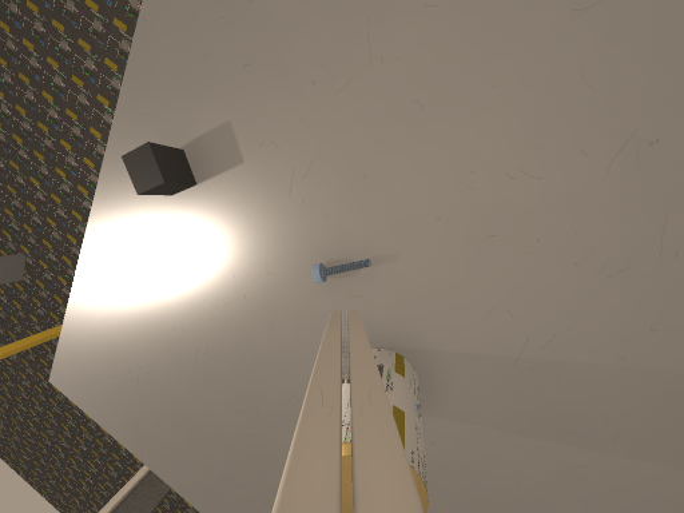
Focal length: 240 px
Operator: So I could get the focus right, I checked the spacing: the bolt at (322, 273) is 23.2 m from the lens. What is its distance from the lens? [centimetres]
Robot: Roughly 23.2cm. The 23.2 m figure must have the wrong number or unit.
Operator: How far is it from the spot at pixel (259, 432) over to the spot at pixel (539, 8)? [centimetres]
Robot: 49.7cm.
